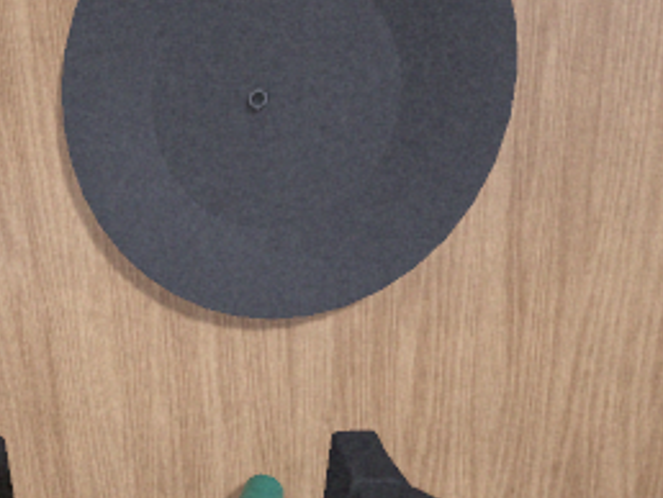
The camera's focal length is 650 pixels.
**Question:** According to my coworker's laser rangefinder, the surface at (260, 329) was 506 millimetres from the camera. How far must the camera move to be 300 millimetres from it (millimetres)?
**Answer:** 206

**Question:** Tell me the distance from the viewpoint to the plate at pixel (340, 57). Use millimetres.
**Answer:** 468

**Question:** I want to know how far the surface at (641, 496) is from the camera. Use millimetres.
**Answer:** 502

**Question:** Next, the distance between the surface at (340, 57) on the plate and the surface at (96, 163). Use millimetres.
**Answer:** 185

